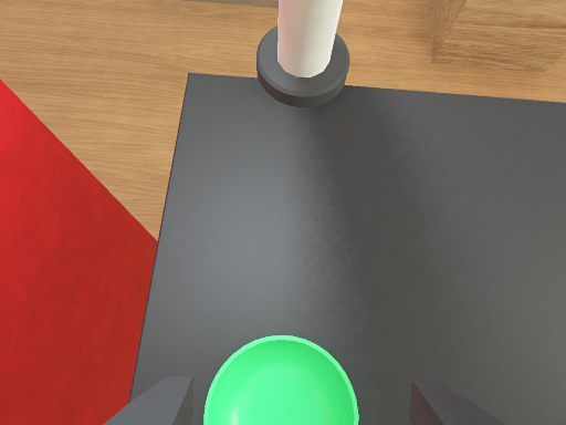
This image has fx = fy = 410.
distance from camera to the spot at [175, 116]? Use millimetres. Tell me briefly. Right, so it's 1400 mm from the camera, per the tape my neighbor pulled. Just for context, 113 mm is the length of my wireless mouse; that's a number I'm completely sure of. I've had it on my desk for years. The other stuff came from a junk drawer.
The depth of the spot at [175, 116] is 1400 mm.
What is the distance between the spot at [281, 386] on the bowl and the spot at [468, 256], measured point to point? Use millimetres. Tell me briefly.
The spot at [281, 386] on the bowl and the spot at [468, 256] are 185 mm apart.
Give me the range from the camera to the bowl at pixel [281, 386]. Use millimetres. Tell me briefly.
Seen from the camera, the bowl at pixel [281, 386] lies at a depth of 298 mm.
